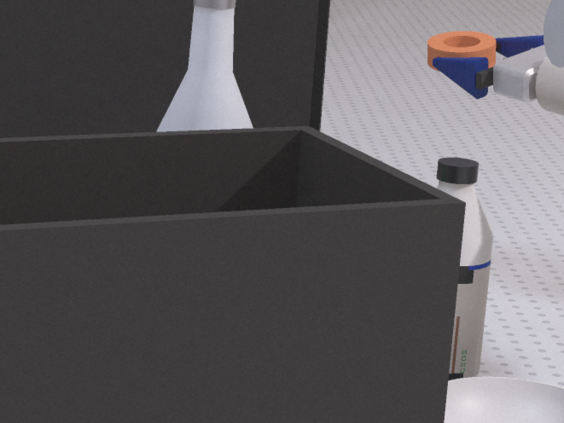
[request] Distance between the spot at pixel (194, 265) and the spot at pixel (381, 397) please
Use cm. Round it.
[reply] 15 cm
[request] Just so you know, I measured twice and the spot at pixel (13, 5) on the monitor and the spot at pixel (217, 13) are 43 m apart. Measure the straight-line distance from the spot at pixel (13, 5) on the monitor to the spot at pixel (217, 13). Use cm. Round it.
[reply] That 43 m doesn't fit this picture. I'd estimate 43 cm.
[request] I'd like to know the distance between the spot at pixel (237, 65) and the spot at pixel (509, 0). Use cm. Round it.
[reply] 191 cm
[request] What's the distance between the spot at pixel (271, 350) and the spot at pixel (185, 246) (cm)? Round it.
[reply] 9 cm
